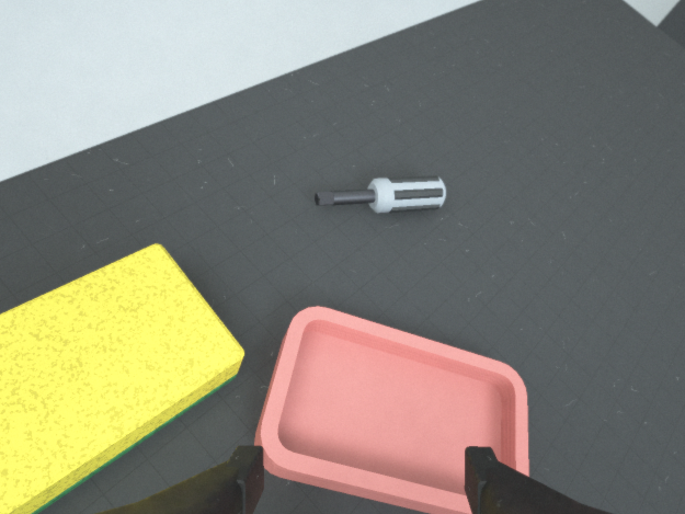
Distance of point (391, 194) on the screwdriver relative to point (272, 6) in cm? 130.6 cm
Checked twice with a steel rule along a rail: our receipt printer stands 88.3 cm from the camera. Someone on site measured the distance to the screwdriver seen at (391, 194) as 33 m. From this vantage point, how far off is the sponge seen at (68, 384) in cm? 21.6 cm
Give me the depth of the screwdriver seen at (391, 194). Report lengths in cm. I think there's been a mix-up: it looks like 33.3 cm, not 33 m.
